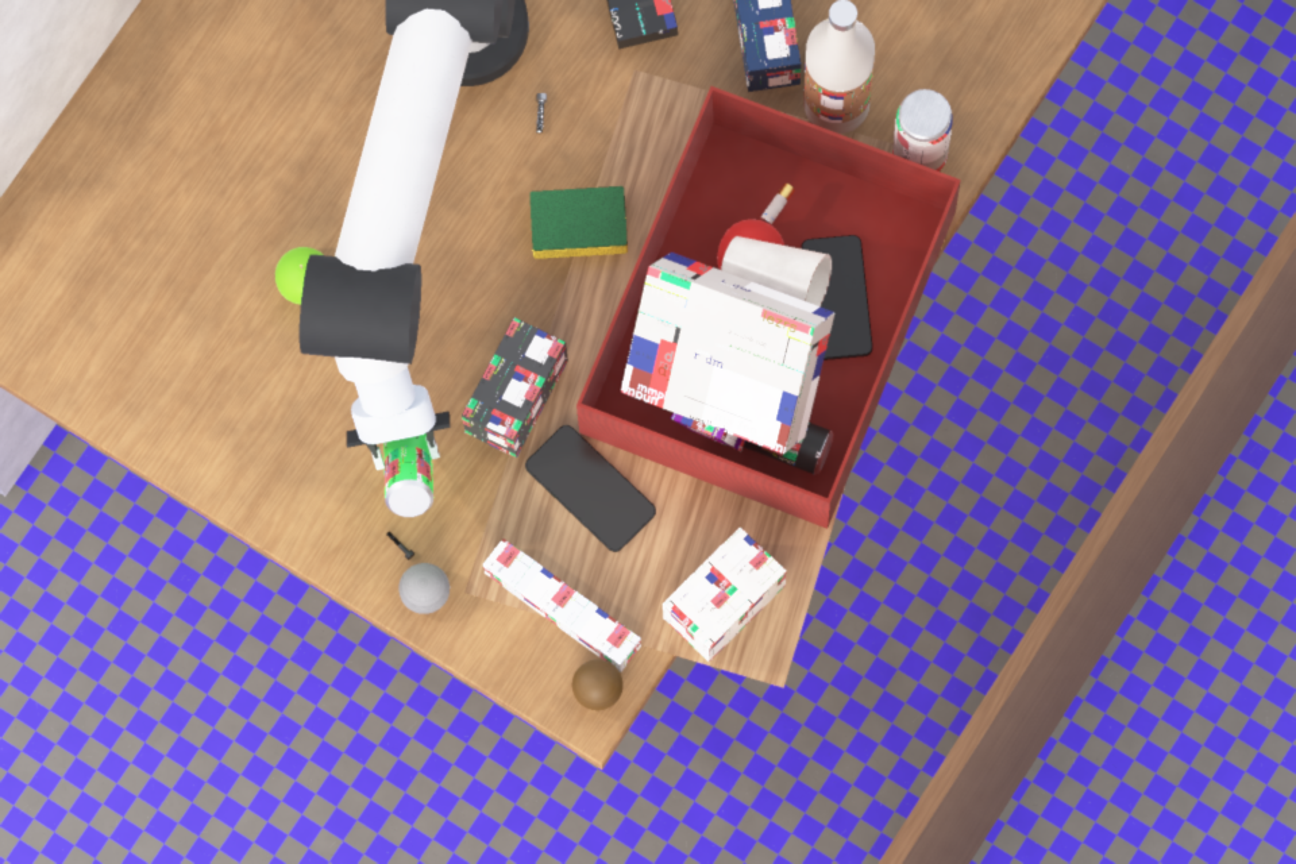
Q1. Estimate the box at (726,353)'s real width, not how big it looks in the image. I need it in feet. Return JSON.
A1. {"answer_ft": 0.7}

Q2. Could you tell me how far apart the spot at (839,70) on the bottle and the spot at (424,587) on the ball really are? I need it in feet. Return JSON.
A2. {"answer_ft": 2.4}

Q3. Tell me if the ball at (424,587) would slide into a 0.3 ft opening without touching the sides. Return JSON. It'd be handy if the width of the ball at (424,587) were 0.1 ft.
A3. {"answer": true}

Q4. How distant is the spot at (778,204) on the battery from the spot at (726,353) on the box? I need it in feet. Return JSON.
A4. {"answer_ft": 0.8}

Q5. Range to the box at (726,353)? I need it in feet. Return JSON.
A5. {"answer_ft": 16.7}

